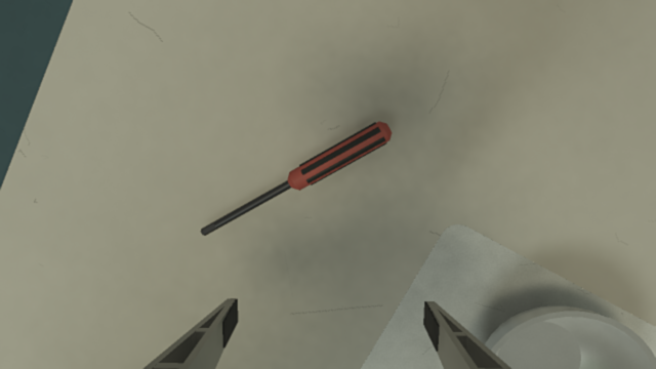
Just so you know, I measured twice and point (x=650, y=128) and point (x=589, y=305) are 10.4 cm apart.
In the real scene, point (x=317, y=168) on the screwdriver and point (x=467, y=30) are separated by 11.1 cm, point to point.
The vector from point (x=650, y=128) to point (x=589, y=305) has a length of 10.4 cm.
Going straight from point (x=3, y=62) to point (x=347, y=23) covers 101.5 cm.
